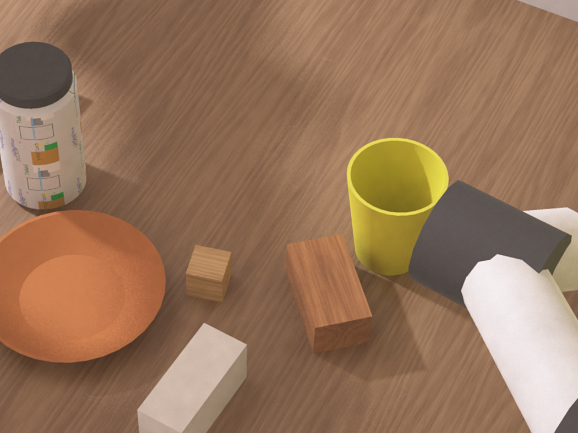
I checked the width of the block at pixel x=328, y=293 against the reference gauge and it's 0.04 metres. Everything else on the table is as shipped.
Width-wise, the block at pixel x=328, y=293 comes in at 0.04 metres.
